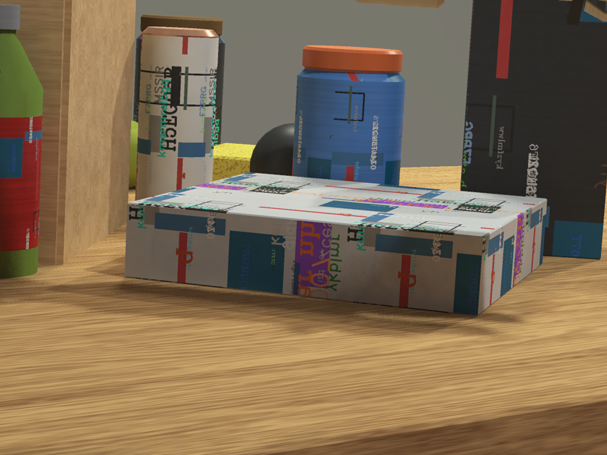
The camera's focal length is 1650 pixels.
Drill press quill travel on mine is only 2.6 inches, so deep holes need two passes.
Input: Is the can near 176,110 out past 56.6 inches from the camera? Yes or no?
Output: no
